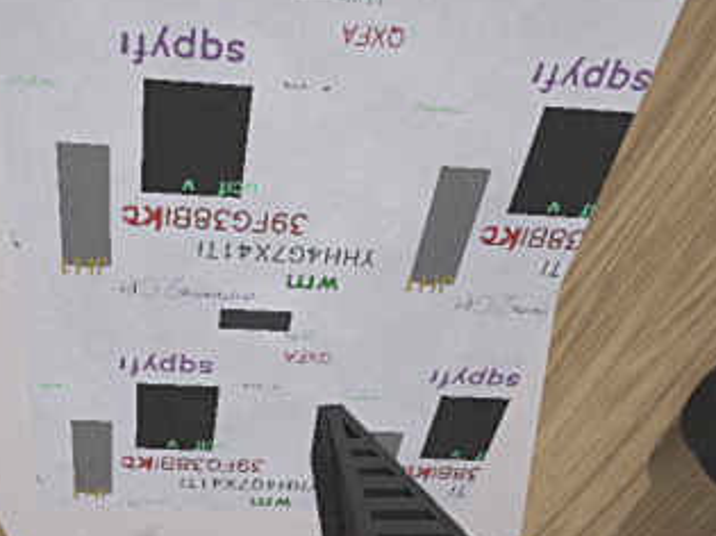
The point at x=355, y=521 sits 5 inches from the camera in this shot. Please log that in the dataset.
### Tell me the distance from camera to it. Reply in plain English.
5 inches.

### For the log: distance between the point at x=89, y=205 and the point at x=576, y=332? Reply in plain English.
I get 8 inches.

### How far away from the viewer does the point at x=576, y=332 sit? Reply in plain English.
14 inches.

